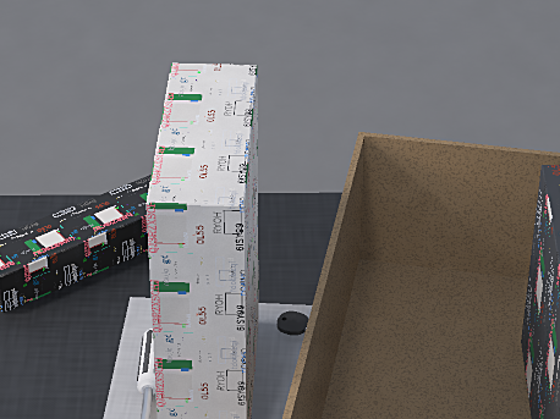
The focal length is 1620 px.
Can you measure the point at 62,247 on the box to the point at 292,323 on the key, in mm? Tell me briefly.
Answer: About 186mm apart.
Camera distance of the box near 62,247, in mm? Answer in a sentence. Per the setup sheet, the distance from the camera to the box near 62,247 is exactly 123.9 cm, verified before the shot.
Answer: That's 1239mm.
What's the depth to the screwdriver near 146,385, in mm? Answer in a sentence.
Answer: The depth is 1146mm.
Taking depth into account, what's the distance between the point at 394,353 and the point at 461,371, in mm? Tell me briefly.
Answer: 51mm
